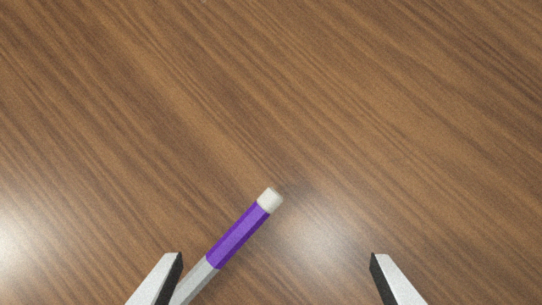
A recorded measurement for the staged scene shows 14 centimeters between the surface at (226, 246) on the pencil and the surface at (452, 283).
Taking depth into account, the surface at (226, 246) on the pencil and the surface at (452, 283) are 14 centimeters apart.
